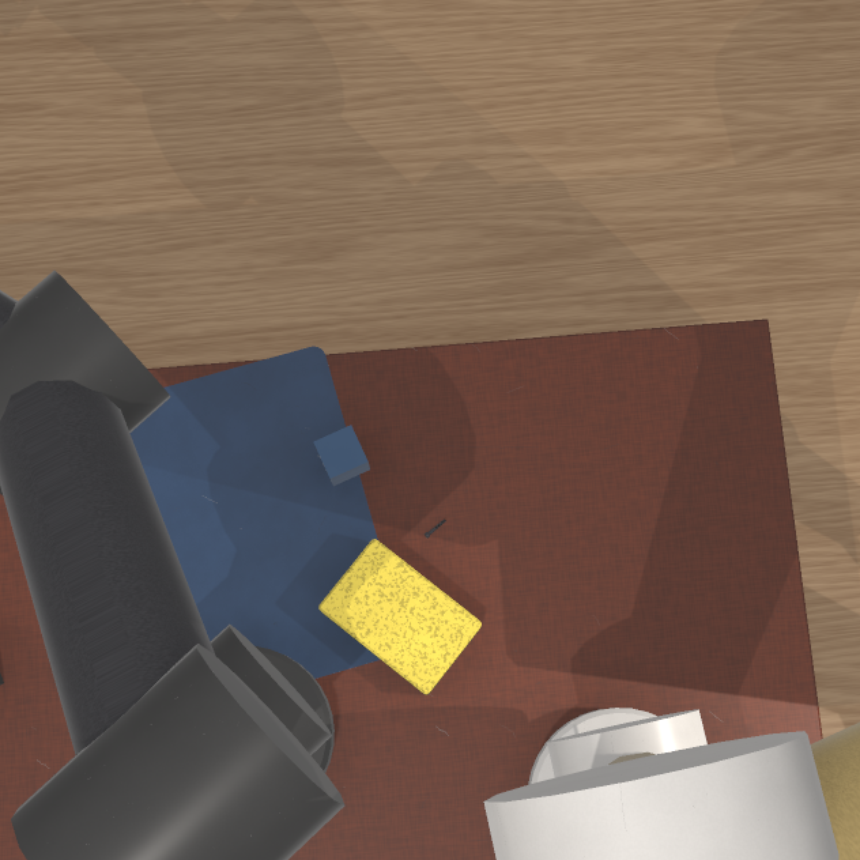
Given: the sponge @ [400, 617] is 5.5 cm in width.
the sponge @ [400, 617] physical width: 5.5 cm.
